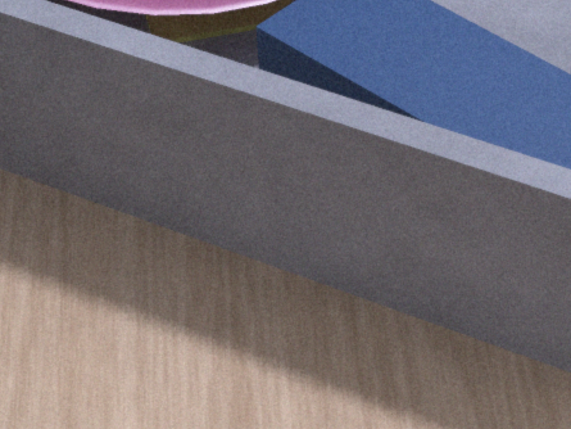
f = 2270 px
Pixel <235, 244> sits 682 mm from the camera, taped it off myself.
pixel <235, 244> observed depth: 682 mm
